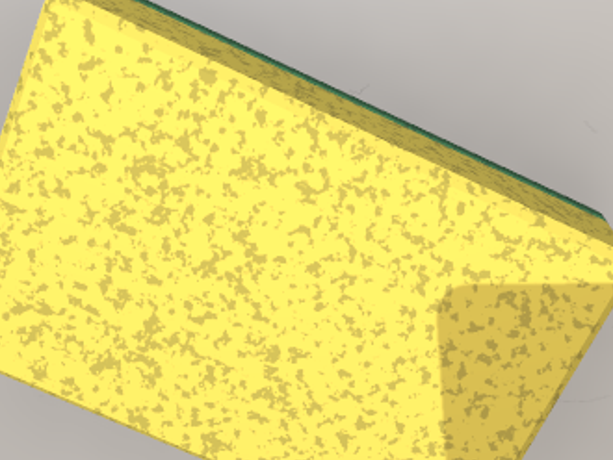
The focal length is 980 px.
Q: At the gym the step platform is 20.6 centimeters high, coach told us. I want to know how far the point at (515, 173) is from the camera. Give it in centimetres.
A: 19.9 centimeters
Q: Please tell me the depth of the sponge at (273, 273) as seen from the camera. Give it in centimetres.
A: 18.1 centimeters
